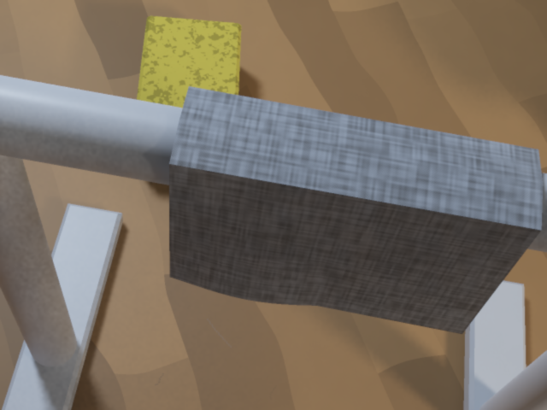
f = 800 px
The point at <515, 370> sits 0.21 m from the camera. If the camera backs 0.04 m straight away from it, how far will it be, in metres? 0.25
